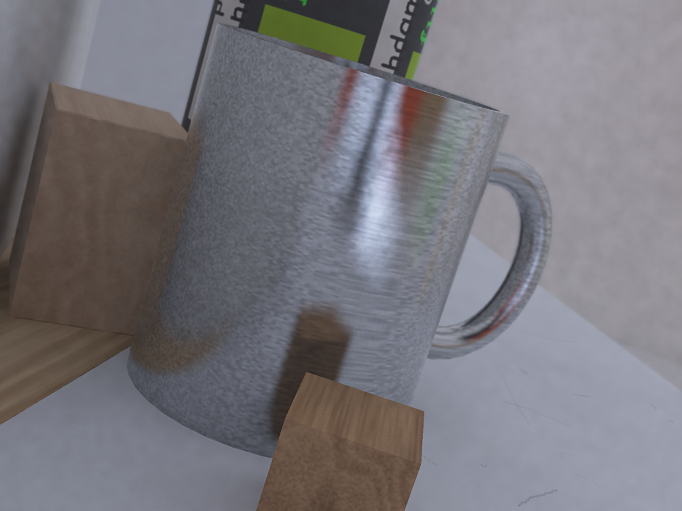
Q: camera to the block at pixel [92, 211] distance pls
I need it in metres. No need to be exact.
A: The range from the camera to the block at pixel [92, 211] is 0.25 metres.
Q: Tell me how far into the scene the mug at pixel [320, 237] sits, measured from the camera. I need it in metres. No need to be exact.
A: The distance between the lens and the mug at pixel [320, 237] is 0.2 metres.
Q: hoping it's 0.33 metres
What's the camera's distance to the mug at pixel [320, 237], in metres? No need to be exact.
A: The mug at pixel [320, 237] is at a depth of 0.2 metres.
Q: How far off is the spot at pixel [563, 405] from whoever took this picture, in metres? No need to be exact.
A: The spot at pixel [563, 405] has a depth from the camera of 0.32 metres.
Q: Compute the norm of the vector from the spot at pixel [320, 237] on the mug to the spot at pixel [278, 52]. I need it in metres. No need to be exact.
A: From the spot at pixel [320, 237] on the mug to the spot at pixel [278, 52] it is 0.04 metres.
